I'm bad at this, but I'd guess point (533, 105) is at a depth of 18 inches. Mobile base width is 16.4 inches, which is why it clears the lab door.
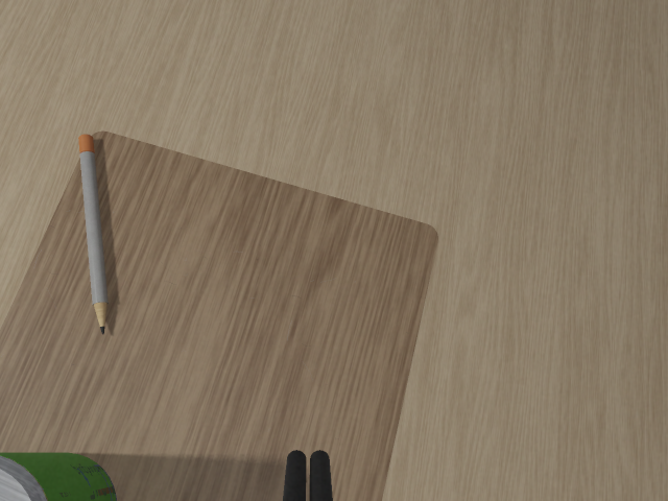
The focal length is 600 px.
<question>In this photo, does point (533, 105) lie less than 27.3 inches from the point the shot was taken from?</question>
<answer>yes</answer>
